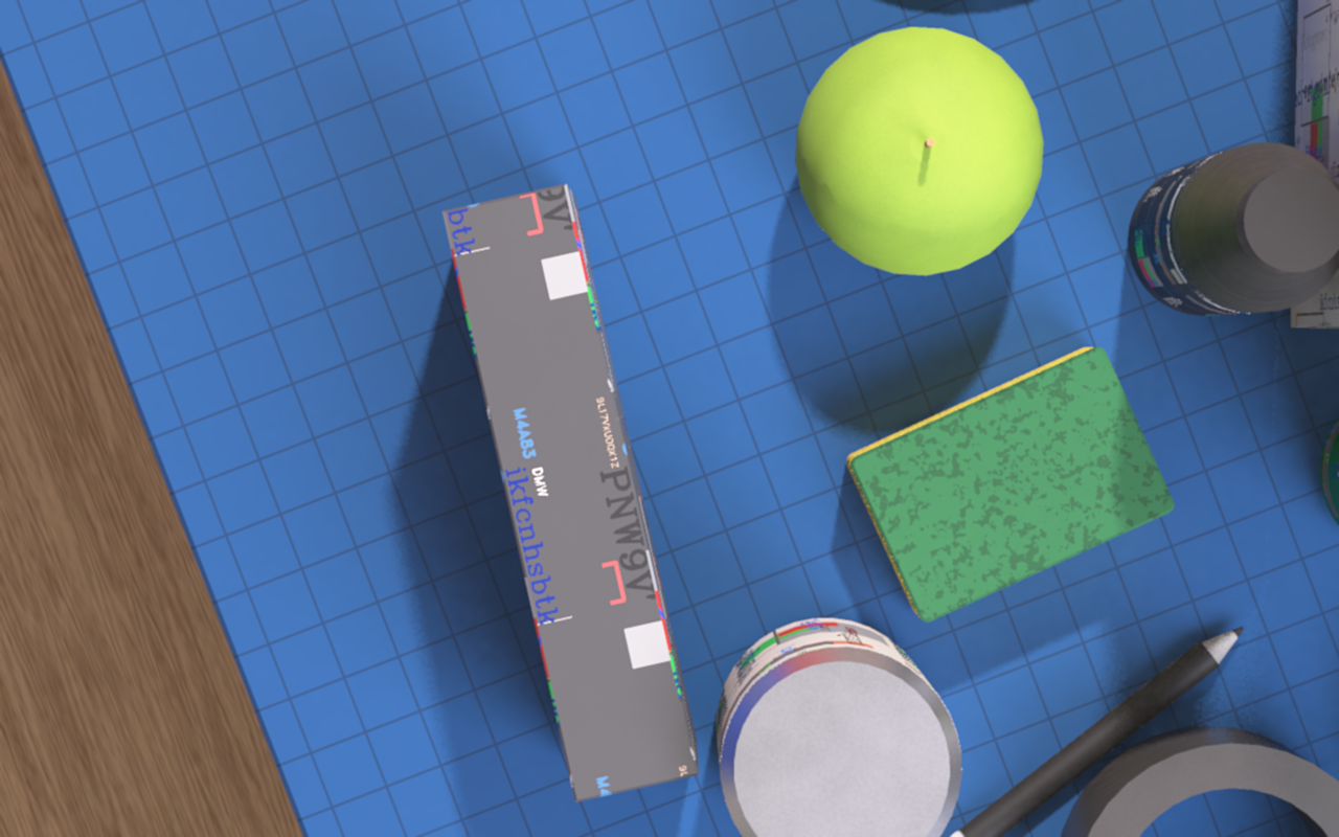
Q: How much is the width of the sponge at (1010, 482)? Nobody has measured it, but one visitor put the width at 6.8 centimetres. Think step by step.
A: Depth ≈ 101.6 cm
Opposite edges: (972, 399), (1049, 568)
Apparent size = √((1049 − 972)² + (568 − 399)²) = 186 px
Focal length ≈ 3070 px
True size = depth × apparent size / focal length = 101.6 × 186 / 3070 = 6.2 cm
